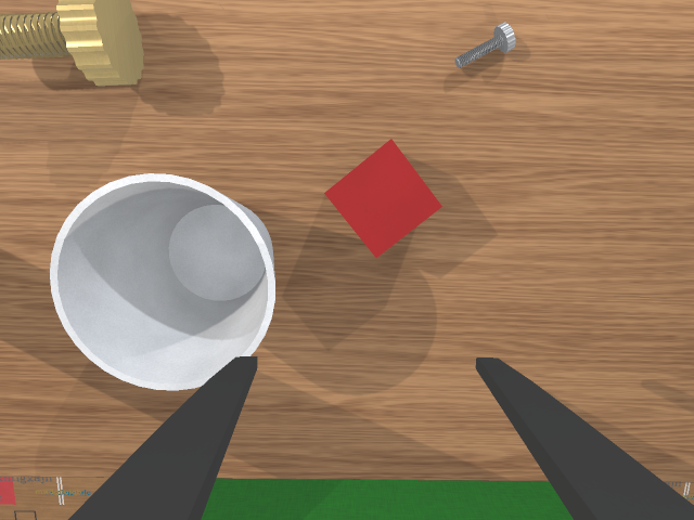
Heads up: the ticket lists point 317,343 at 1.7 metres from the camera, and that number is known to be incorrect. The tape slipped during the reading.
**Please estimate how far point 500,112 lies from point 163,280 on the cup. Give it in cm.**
Around 21.3 cm.

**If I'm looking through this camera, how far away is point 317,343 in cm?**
Around 26.9 cm.

